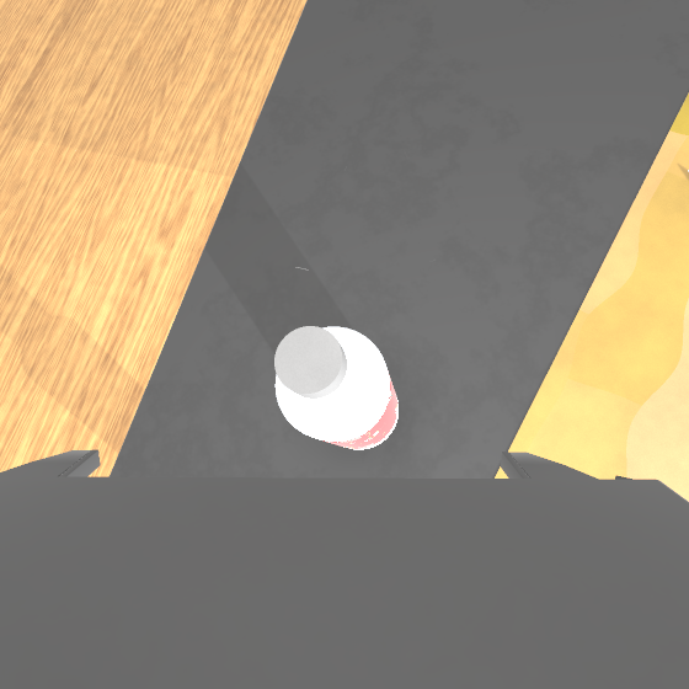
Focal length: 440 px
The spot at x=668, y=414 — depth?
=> 309mm
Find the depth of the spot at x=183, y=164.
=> 1592mm
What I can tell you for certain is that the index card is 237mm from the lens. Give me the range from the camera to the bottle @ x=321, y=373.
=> 188mm
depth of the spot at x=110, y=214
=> 1586mm
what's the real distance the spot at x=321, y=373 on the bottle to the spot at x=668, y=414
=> 267mm
